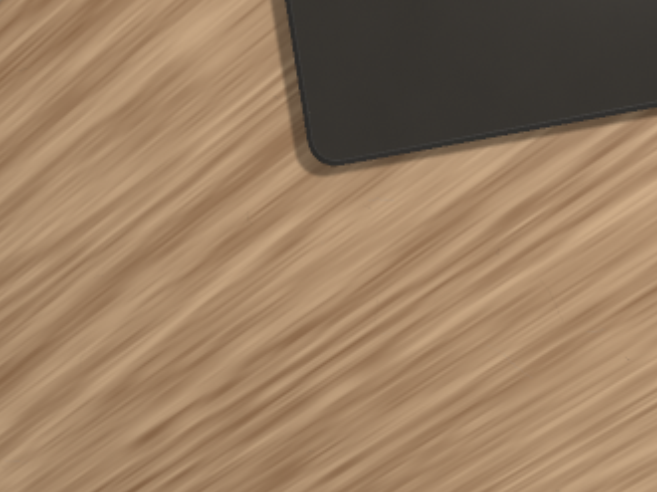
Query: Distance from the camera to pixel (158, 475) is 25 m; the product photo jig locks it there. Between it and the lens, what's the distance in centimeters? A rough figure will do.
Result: 25 m can't be right. It looks like about 25 cm.
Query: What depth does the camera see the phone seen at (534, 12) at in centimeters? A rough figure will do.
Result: It's roughly 23 cm from the lens.
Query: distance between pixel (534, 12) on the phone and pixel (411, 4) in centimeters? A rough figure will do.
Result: Roughly 4 cm.
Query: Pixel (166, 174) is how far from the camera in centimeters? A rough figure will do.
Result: Looks like 24 cm.
